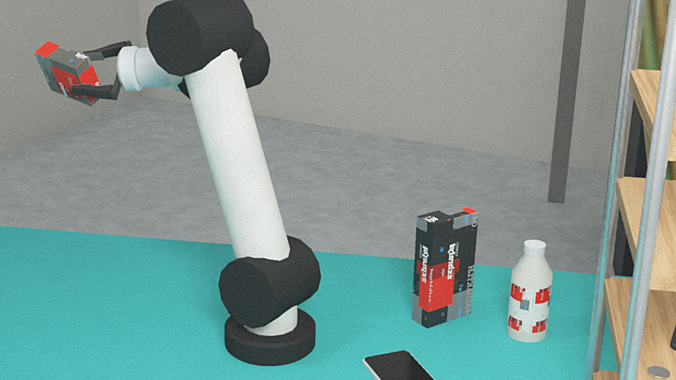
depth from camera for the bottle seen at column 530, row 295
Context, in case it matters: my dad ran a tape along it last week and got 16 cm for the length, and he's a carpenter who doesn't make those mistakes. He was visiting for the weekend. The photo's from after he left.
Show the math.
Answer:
Physical size = 16.0 cm (given)
Edges: (525, 341), (535, 240)
Size in the image = √((535 − 525)² + (341 − 240)²) = 101 px
Focal length ≈ 1090 px
Depth = focal length × physical size ÷ size in the image = 1090 × 16.0 ÷ 101 = 172.7 cm
